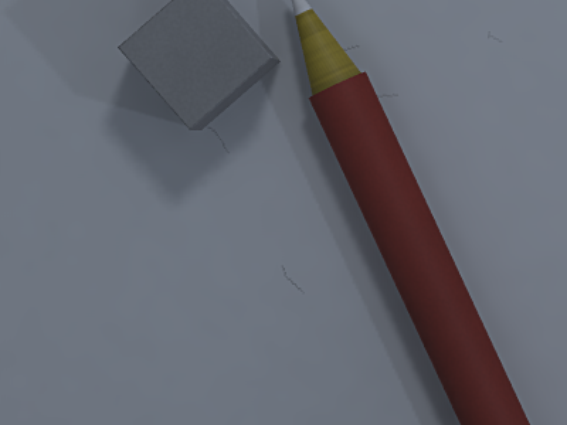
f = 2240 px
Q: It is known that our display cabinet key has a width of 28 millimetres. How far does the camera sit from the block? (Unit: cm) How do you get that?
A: Physical span ≈ 2.4 cm
Opposite edges: (156, 91), (241, 17)
Apparent span = √((241 - 156)² + (91 - 17)²) = 113 px
Distance = focal length × physical span / apparent span = 2240 × 2.4 / 113 = 47.6 cm
